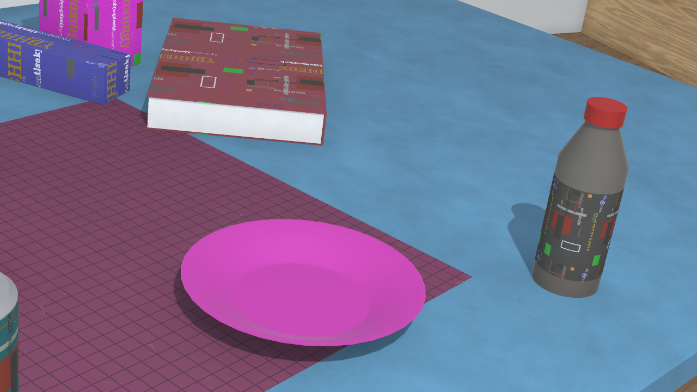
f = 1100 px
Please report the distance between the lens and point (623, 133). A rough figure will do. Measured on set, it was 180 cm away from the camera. The camera is separated from point (623, 133) by 180 cm.
